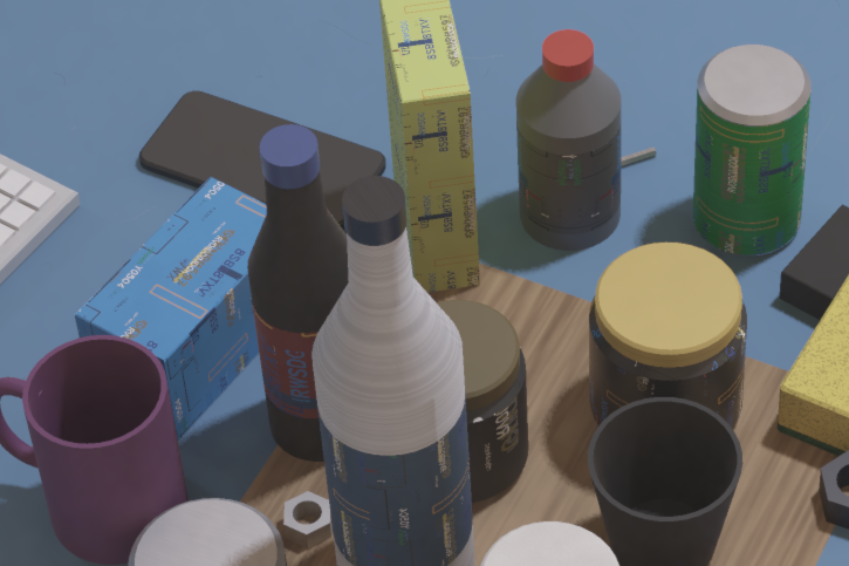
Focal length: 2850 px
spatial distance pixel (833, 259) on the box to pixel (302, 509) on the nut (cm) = 35
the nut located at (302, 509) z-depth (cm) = 159
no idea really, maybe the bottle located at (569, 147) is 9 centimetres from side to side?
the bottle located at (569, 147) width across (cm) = 6
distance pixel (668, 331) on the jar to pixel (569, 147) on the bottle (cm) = 15
